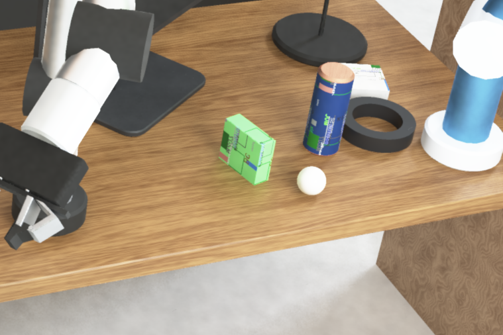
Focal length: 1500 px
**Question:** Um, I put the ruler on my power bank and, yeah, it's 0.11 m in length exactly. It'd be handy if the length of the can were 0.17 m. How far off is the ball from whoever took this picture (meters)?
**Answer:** 2.08

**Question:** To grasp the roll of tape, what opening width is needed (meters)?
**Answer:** 0.1

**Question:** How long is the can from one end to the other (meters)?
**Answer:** 0.14

